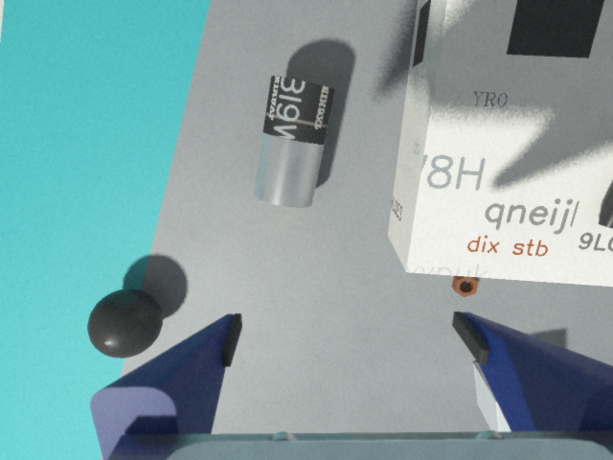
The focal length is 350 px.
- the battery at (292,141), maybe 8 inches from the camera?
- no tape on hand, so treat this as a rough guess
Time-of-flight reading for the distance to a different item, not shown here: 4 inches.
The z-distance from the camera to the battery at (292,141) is 7 inches.
